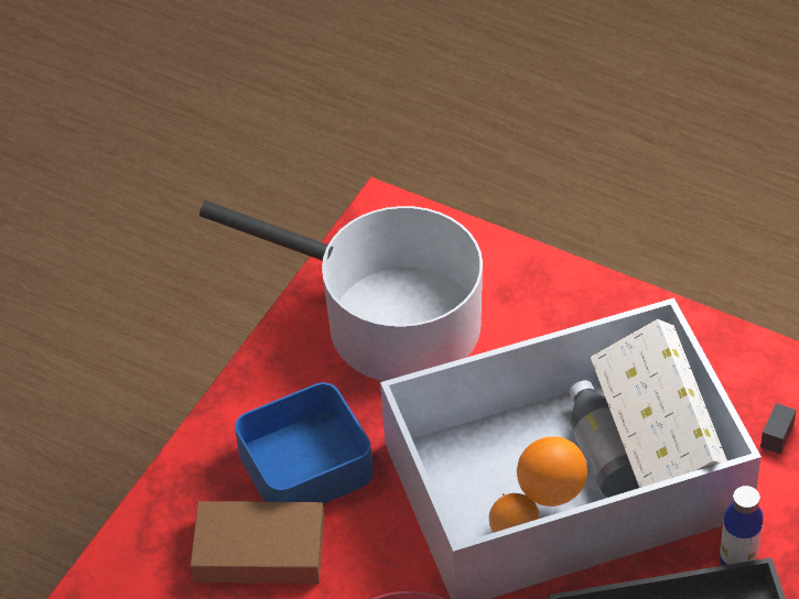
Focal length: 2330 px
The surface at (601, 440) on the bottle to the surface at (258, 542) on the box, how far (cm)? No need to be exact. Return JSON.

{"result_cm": 42}

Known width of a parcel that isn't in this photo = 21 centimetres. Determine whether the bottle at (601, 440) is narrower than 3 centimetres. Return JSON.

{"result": false}

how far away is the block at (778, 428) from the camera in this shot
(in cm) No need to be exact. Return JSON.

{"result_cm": 285}

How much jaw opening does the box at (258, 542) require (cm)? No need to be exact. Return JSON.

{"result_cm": 10}

